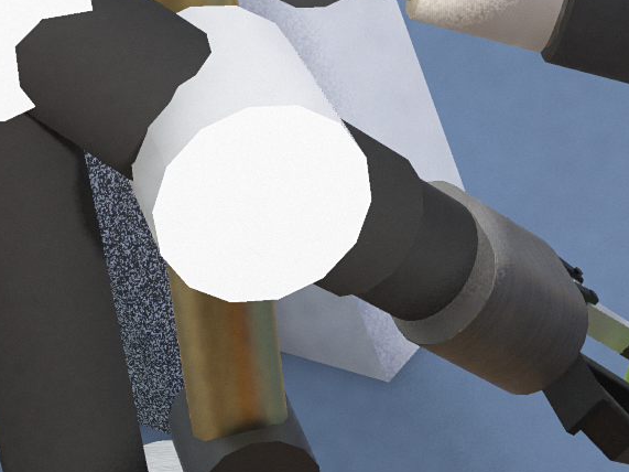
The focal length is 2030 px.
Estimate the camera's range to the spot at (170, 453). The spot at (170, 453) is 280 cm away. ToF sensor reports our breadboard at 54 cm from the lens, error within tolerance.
According to the information above, 280 cm.
